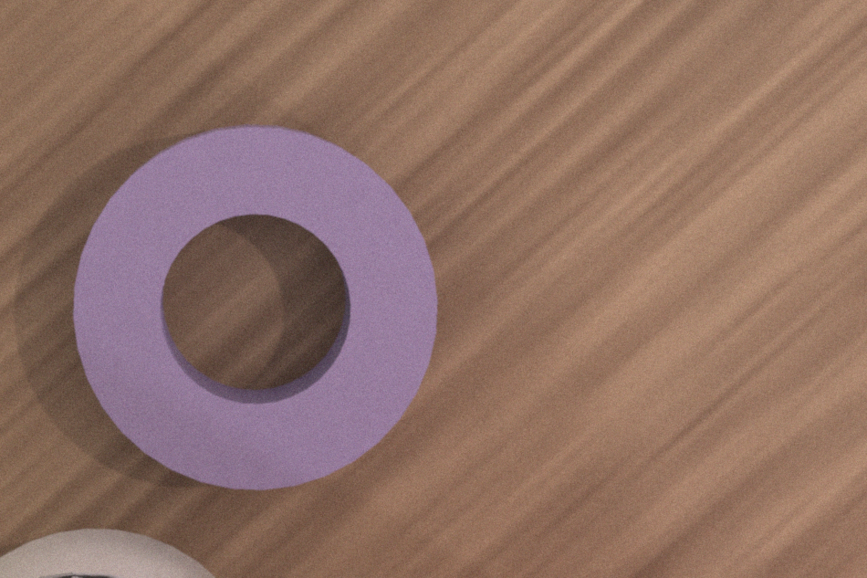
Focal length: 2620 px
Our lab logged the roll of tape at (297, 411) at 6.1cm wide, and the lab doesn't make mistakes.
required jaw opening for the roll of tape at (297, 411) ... 6.1cm.
